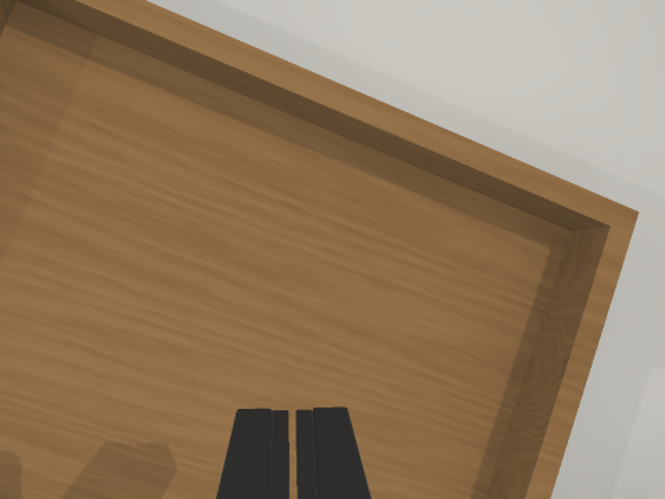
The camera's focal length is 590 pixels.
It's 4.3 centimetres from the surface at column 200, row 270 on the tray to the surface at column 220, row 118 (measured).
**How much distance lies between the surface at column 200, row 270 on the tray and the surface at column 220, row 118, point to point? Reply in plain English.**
It comes to 4.3 centimetres.

